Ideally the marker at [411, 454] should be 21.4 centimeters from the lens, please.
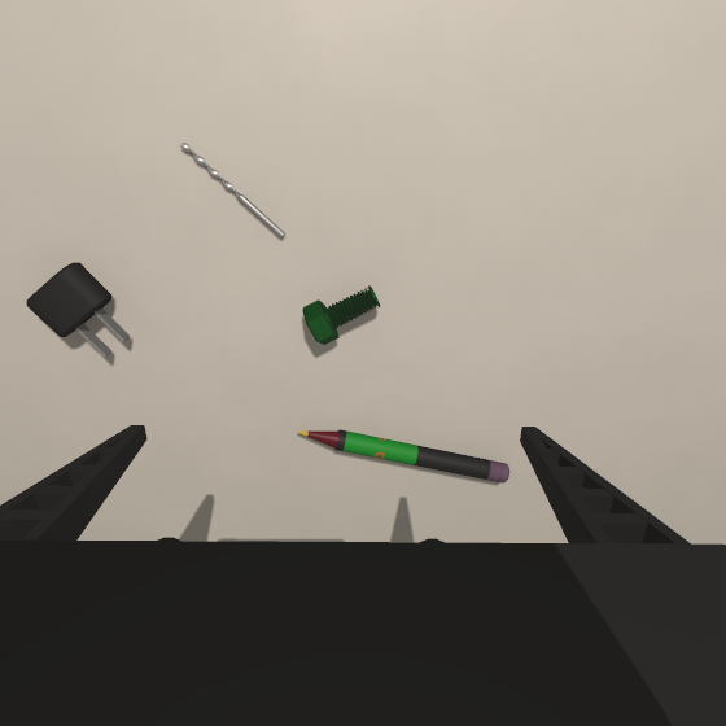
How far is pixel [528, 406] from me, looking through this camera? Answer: About 27.2 centimeters
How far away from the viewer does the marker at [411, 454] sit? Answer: About 26.8 centimeters
